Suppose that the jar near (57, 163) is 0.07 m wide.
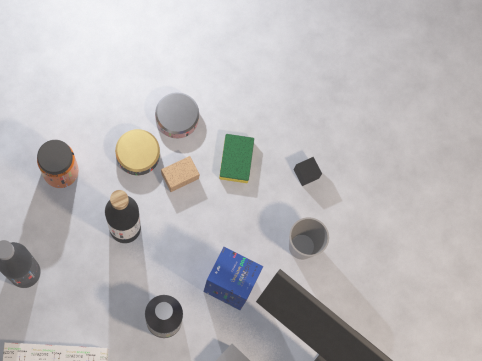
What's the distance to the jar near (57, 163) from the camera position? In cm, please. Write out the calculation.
Real size = 7.0 cm (as stated)
Edges: (40, 170), (75, 156)
Apparent size = sqrt((75 - 40)^2 + (170 - 156)^2) = 38 px
Focal length: about 920 px
Depth = focal length * real size / apparent size = 920 * 7.0 / 38 = 169.5 cm
